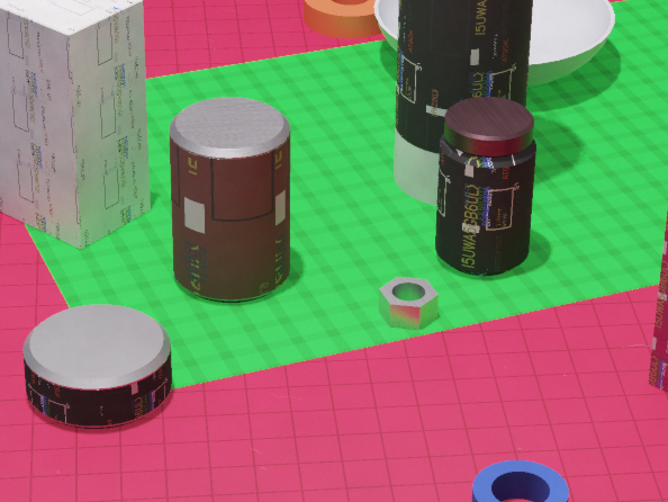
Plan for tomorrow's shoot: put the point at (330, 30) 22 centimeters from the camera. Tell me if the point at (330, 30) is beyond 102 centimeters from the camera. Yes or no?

yes

